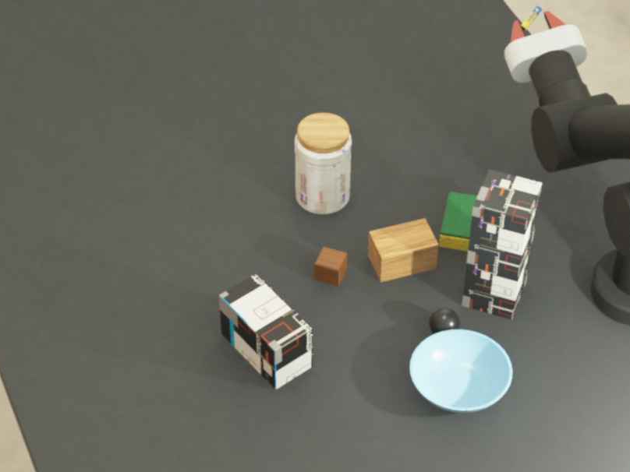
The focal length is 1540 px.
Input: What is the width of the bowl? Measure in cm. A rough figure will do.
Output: 14 centimetres.
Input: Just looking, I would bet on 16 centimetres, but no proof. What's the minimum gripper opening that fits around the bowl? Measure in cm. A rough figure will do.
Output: 14 centimetres.
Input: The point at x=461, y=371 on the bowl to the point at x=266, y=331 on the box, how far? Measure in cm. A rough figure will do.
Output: 28 centimetres.
